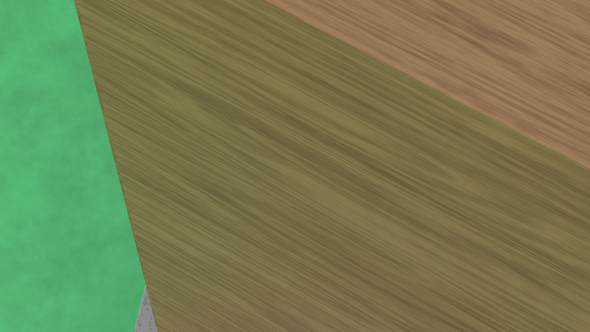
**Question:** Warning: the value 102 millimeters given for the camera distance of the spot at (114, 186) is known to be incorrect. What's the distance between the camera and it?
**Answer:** 1938 millimeters.

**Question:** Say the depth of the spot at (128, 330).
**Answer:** 1841 millimeters.

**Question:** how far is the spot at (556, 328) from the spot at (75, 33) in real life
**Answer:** 1470 millimeters.

